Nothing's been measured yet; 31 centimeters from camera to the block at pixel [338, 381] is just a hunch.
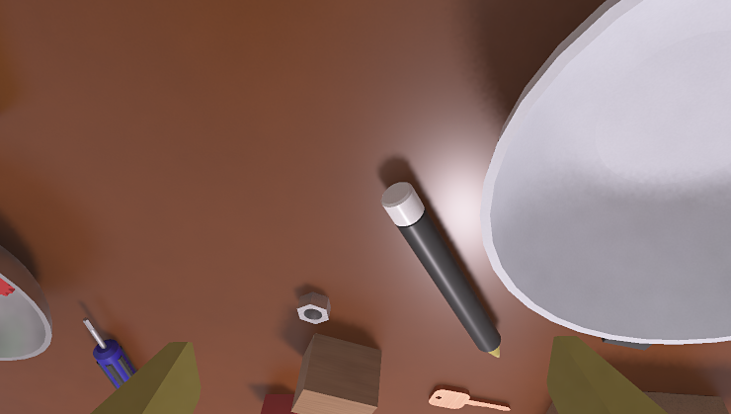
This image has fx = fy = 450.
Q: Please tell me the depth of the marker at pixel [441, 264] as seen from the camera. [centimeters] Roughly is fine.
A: about 20 centimeters
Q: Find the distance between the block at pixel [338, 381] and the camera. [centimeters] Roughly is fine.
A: about 25 centimeters
